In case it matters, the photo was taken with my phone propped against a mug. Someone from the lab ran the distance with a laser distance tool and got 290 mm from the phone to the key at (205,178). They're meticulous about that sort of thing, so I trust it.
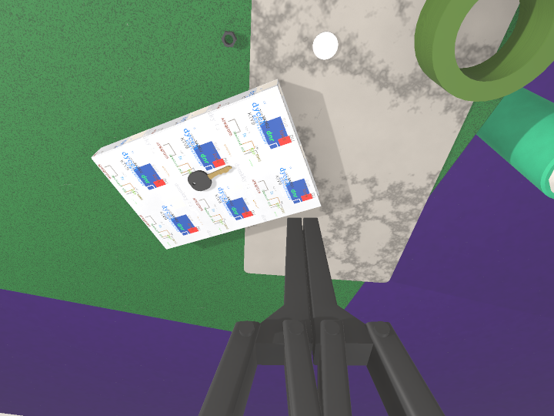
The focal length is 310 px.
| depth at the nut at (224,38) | 236 mm |
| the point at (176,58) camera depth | 249 mm |
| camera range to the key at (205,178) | 290 mm |
